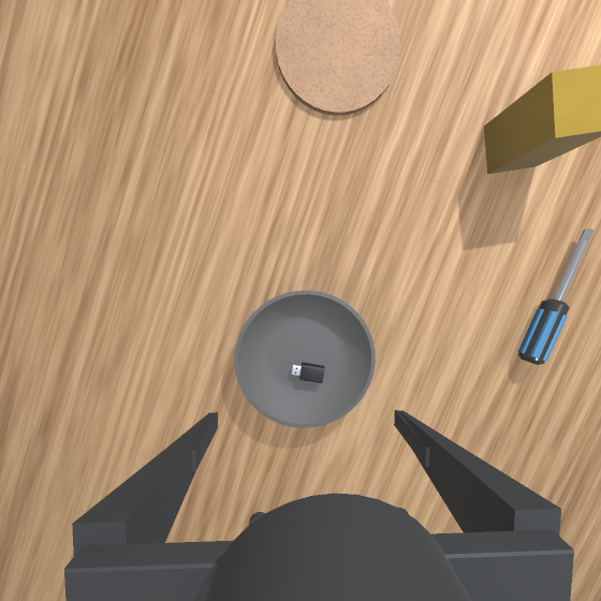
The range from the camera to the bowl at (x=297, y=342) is 200 mm.
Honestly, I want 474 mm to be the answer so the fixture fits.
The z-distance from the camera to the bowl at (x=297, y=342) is 200 mm.
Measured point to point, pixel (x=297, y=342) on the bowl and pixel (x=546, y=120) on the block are 215 mm apart.
